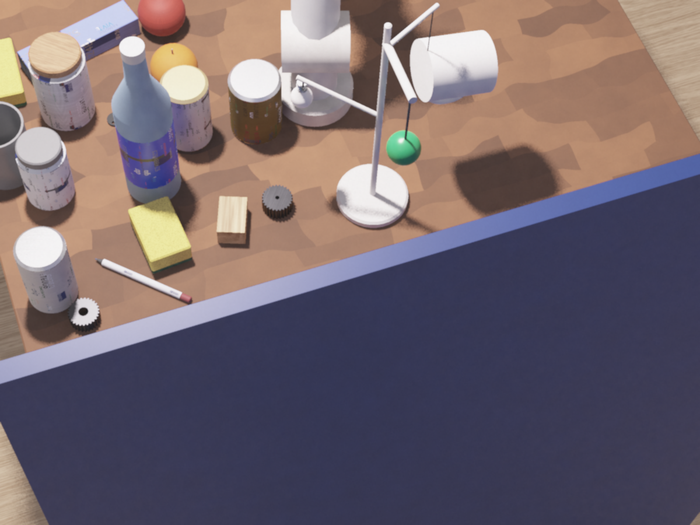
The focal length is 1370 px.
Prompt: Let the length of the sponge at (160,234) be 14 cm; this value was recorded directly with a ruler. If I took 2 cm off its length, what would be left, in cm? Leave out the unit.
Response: 12

